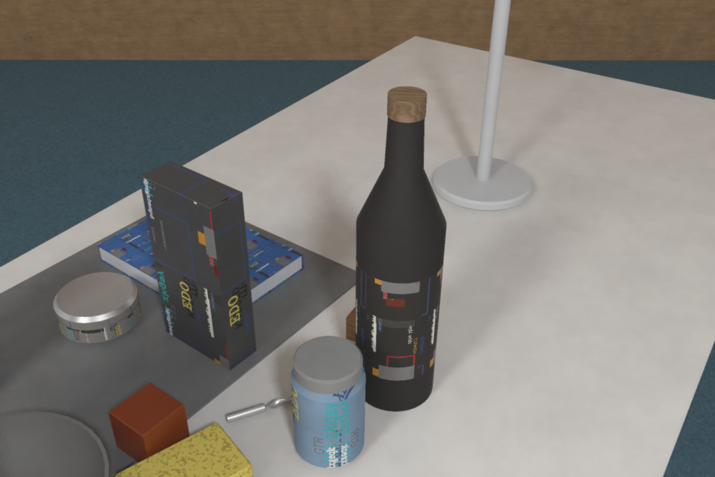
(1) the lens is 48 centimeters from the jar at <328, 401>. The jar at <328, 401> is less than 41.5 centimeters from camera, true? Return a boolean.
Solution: False
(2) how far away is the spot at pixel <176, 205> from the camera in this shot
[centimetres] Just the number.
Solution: 53.7
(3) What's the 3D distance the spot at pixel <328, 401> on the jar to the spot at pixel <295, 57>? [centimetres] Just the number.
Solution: 243.9
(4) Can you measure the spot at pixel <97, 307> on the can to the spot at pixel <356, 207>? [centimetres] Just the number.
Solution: 29.9
